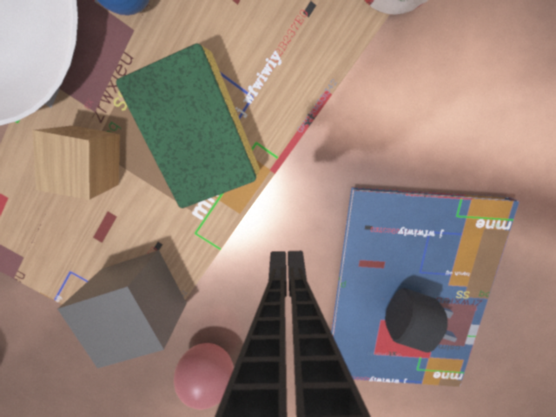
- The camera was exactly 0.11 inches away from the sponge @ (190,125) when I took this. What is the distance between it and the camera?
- Roughly 8.8 inches. The 0.11 inches figure must have the wrong number or unit.
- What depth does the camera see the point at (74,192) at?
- around 9.2 inches
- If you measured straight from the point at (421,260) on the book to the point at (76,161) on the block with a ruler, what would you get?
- around 11.3 inches
